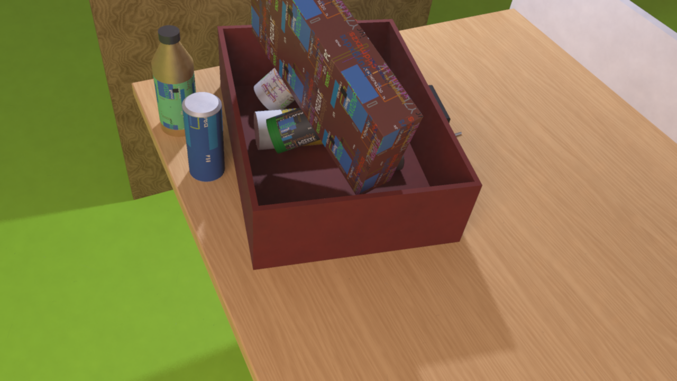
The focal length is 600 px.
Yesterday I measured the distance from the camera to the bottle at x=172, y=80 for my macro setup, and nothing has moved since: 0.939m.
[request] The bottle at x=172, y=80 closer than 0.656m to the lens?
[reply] no
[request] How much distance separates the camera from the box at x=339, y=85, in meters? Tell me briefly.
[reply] The range from the camera to the box at x=339, y=85 is 0.729m.
